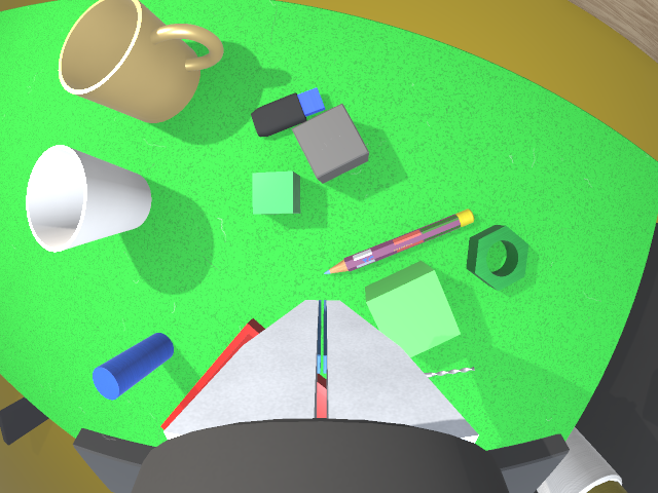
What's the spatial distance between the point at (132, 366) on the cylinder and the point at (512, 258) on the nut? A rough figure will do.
Around 28 cm
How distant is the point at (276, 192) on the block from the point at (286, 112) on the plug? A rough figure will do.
Around 6 cm
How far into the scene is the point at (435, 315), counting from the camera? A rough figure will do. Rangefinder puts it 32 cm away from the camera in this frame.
32 cm
